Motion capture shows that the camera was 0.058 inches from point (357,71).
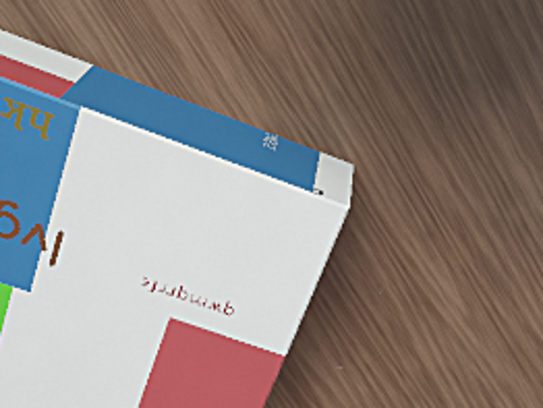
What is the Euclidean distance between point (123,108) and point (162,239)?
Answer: 1.5 inches
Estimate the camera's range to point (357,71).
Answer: I think there's been a mix-up: it looks like 11.2 inches, not 0.058 inches.
